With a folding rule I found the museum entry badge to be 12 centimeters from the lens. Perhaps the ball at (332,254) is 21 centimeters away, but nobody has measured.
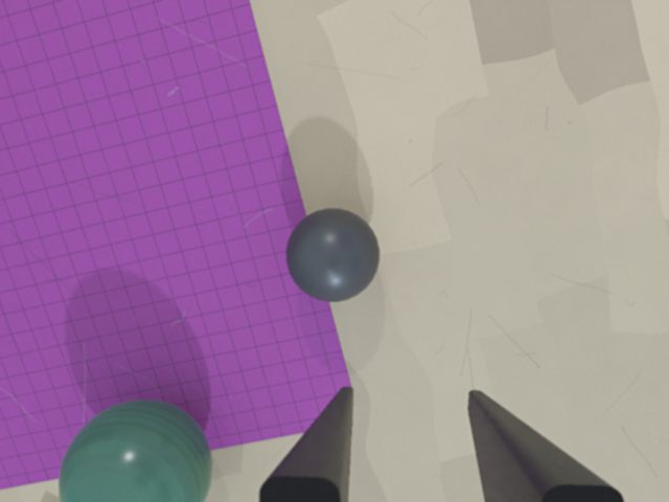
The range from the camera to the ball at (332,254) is 23.9 centimeters.
